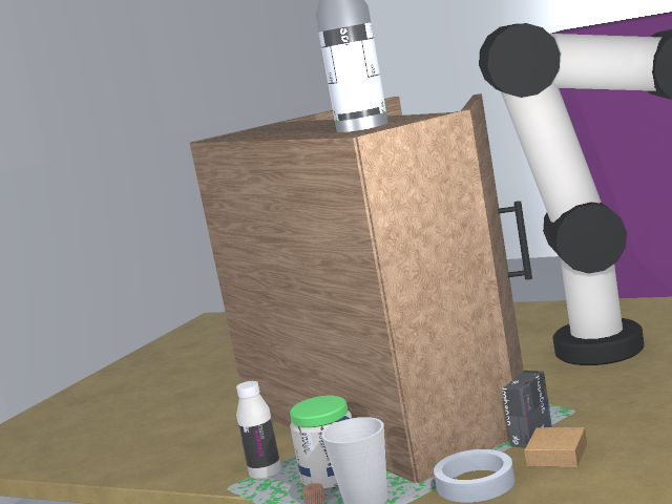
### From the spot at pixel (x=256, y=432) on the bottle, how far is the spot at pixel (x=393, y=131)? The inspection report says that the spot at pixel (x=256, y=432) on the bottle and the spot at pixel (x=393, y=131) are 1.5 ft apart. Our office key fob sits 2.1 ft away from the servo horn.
1.5 ft

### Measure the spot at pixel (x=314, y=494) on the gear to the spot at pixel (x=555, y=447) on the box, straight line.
It comes to 1 ft.

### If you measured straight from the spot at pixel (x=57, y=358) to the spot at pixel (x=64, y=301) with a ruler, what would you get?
It comes to 0.8 ft.

